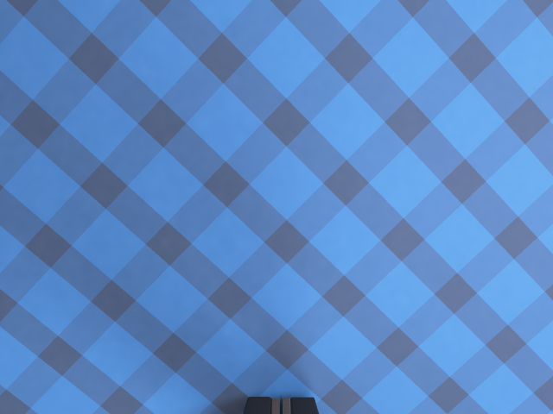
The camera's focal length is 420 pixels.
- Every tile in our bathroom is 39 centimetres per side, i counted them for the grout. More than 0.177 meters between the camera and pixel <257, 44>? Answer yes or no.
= No.
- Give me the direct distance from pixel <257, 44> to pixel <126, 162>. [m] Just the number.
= 0.048
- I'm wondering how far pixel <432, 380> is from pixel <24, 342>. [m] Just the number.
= 0.124
